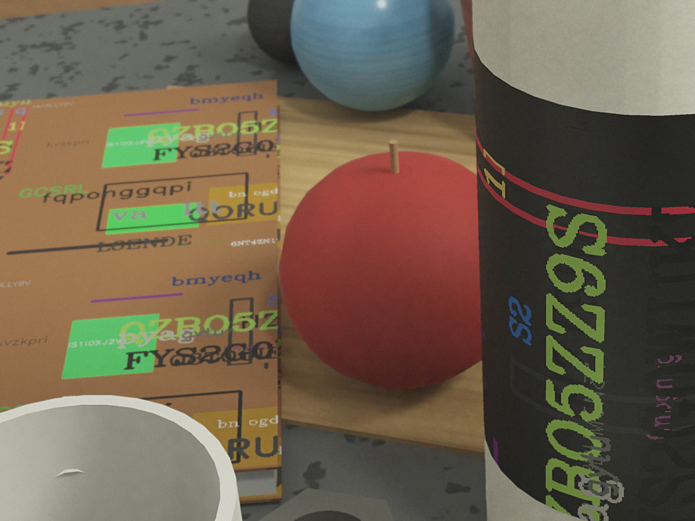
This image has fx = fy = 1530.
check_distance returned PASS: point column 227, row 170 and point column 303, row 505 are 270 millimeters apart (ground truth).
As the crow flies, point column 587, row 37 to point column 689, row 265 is 78 millimeters.
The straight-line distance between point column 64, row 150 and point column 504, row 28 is 440 millimeters.
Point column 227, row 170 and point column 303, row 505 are 270 millimeters apart.
